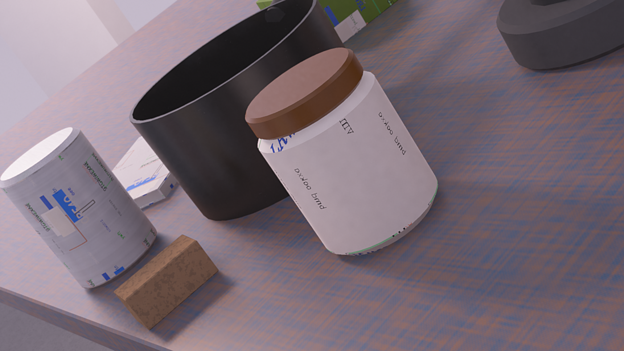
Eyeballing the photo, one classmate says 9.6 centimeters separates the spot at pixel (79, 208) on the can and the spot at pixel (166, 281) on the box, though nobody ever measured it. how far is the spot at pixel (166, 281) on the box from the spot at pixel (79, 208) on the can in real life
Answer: My estimate is 12.5 centimeters.
